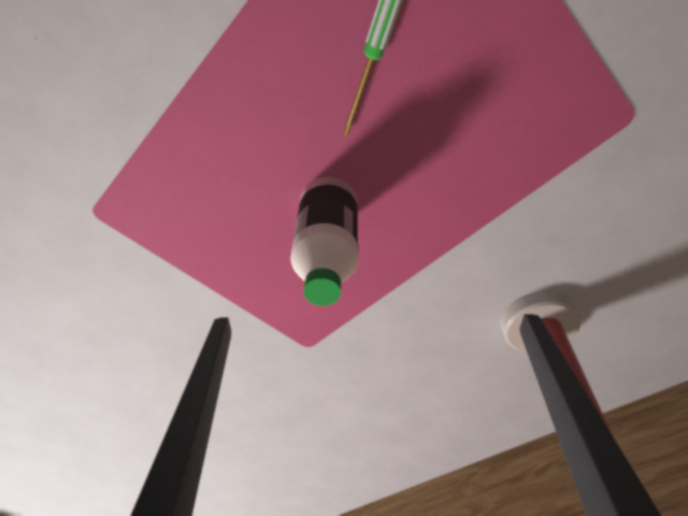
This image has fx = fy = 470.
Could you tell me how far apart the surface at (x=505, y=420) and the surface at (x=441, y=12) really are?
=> 59.5 centimeters.
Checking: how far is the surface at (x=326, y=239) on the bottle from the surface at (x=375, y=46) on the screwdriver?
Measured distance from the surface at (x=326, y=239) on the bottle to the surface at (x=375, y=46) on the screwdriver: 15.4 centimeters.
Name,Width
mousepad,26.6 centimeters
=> 15.4 centimeters.
